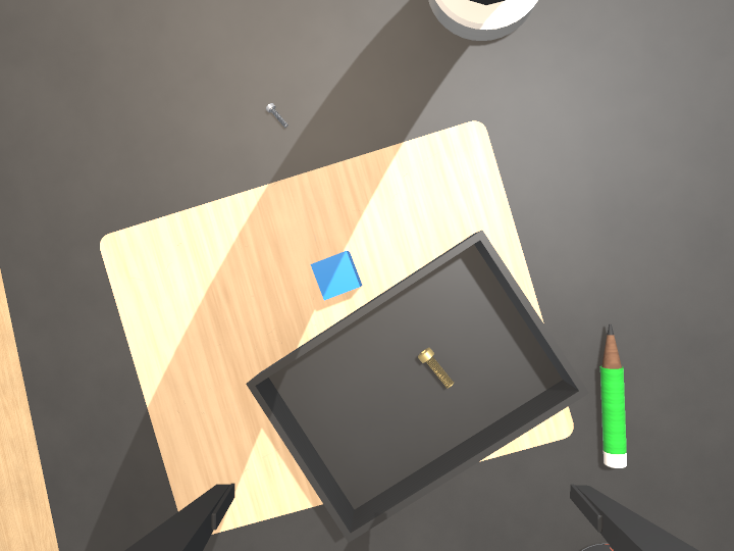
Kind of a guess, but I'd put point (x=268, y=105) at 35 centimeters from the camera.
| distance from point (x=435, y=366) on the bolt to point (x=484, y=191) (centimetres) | 14.4 |
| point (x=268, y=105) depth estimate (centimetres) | 42.2 |
